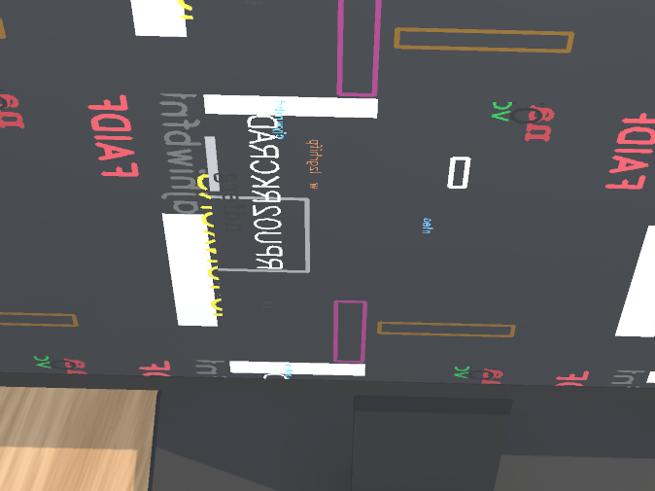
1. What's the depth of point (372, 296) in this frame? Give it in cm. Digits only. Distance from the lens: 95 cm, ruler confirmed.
95
